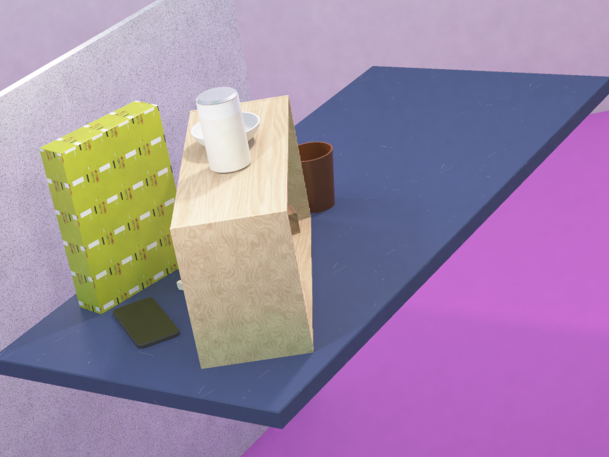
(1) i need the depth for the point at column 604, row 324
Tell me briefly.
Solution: 4.12 m from the camera.
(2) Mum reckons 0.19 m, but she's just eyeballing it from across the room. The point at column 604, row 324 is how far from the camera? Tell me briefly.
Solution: It's roughly 4.12 m from the lens.
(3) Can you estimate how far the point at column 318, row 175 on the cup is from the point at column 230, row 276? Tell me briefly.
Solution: I get 0.51 m.
